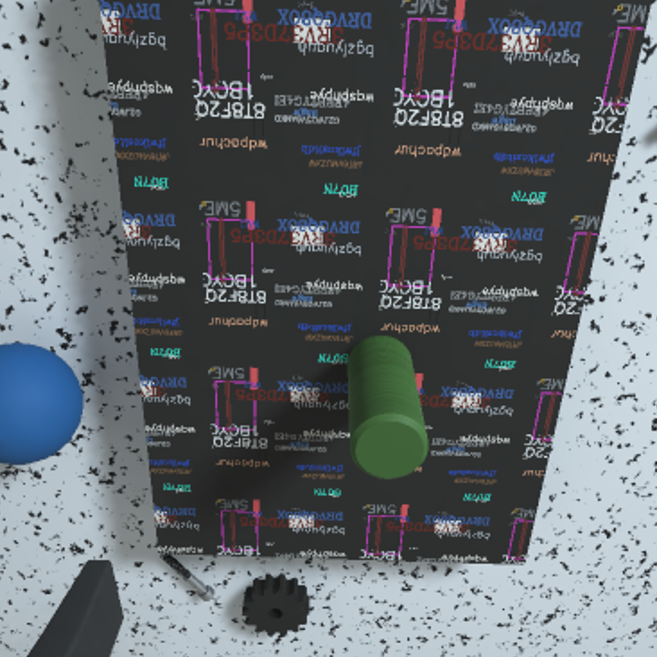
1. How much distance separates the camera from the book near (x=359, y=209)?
Approximately 21.4 centimeters.
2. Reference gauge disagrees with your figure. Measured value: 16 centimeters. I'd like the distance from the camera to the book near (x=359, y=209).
16 centimeters.
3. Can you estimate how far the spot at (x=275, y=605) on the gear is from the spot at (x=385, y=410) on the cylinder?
Approximately 11.4 centimeters.
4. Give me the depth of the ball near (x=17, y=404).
Approximately 16.9 centimeters.
